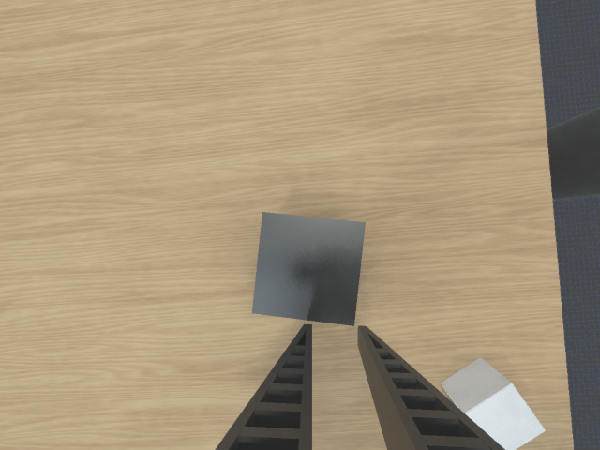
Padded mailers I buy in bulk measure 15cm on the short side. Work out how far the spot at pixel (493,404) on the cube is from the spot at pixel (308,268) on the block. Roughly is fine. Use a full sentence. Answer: The segment joining the spot at pixel (493,404) on the cube and the spot at pixel (308,268) on the block has a length of 14cm.
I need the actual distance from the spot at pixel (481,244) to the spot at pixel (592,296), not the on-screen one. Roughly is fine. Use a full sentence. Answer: Taking depth into account, the spot at pixel (481,244) and the spot at pixel (592,296) are 99cm apart.
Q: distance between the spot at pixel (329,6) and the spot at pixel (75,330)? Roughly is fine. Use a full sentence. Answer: A straight line from the spot at pixel (329,6) to the spot at pixel (75,330) would be 32cm long.
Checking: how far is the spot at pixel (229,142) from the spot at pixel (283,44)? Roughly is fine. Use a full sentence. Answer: The spot at pixel (229,142) and the spot at pixel (283,44) are 8cm apart.
